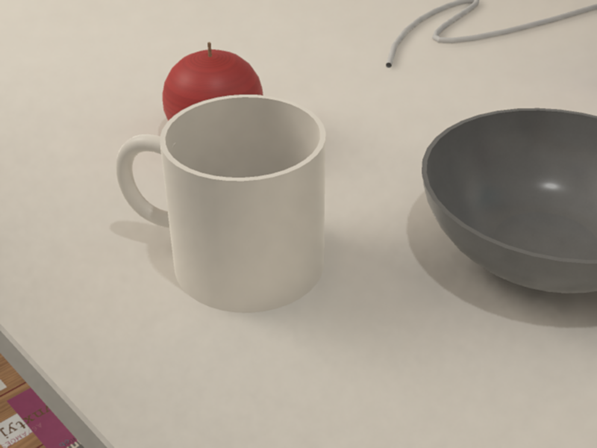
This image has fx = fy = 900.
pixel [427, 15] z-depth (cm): 82.9
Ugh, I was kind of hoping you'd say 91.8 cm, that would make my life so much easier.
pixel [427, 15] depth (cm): 82.9
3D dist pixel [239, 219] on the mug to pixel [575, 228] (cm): 22.7
